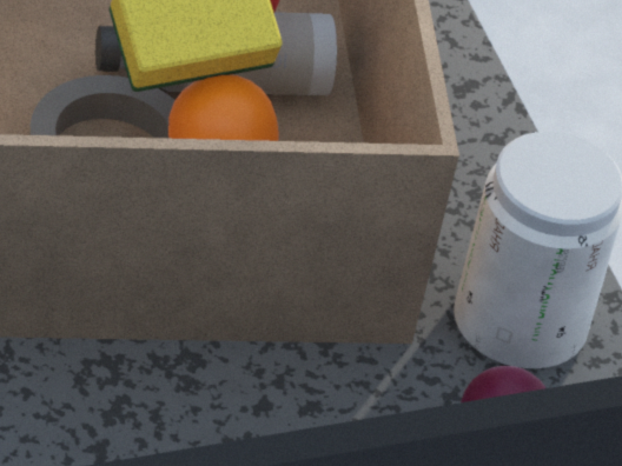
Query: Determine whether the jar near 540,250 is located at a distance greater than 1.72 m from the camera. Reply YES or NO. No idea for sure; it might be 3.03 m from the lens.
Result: YES.
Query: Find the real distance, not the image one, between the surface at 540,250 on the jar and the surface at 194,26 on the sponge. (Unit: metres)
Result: Approx. 0.27 m.
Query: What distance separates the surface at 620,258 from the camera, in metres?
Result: Approx. 4.06 m.
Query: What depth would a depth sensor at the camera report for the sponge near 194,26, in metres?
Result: Approx. 2.82 m.
